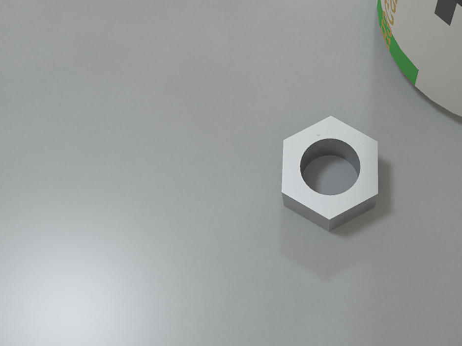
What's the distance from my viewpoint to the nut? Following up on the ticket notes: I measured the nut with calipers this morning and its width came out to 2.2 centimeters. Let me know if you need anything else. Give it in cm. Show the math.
True span ≈ 2.2 cm (your figure)
Edges: (282, 173), (377, 173)
Apparent span = 377 − 282 = 95 px
Focal length ≈ 790 px
Depth = focal length × true span ÷ apparent span = 790 × 2.2 ÷ 95 = 18.3 cm
